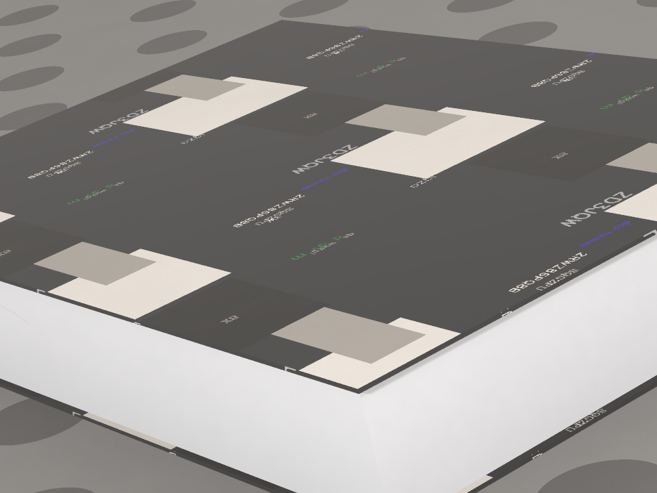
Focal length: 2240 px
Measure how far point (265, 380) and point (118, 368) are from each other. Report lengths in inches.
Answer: 2.2
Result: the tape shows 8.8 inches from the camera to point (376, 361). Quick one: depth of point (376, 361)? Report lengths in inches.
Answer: 8.8
